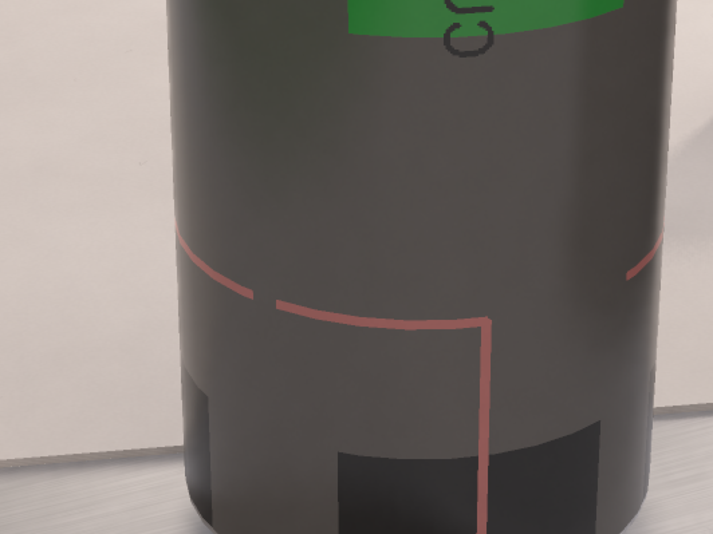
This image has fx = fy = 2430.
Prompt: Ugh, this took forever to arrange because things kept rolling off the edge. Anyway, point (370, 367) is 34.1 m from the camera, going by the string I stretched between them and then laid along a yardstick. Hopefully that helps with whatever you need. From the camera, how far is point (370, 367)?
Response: That 34.1 m doesn't fit this picture. I'd estimate 34.1 cm.

